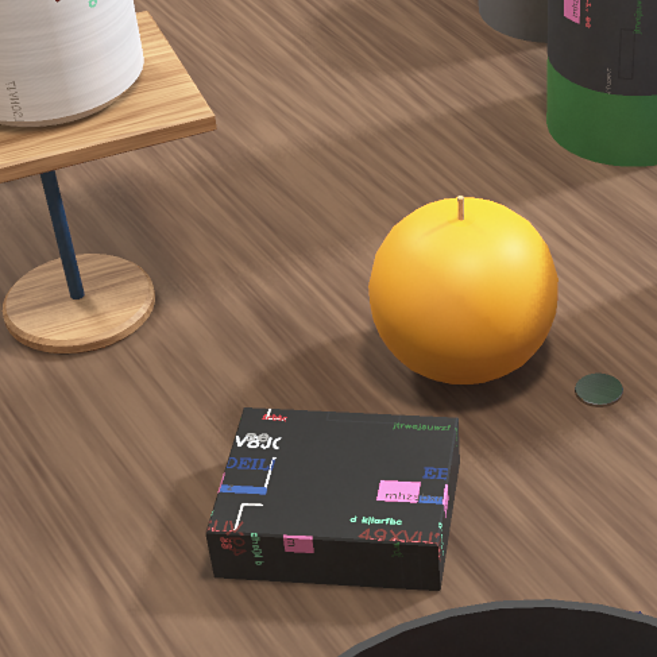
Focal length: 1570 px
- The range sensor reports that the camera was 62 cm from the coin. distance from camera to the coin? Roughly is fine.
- 62 cm.
